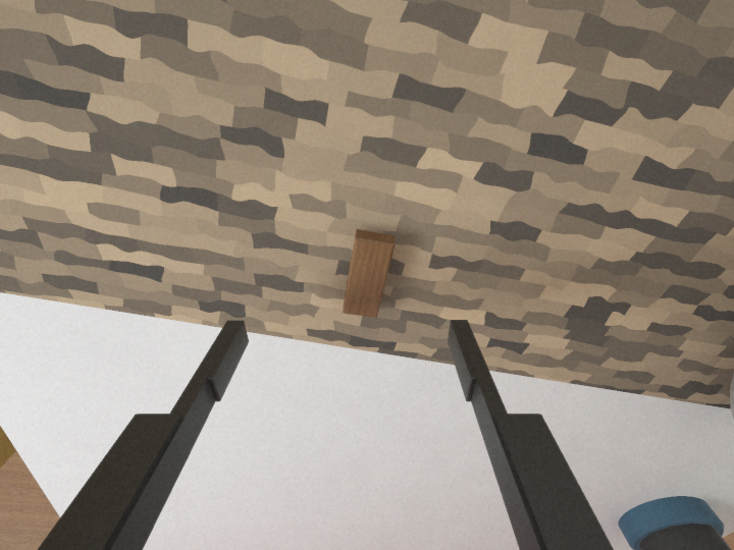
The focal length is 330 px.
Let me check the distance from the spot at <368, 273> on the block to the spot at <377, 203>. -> ~39 mm
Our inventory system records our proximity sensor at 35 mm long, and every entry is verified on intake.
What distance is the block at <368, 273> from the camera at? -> 183 mm or so.
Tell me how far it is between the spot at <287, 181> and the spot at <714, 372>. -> Close to 329 mm.
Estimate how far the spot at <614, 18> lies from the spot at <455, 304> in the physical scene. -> It comes to 152 mm.
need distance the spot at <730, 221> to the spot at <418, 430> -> The distance is about 247 mm.
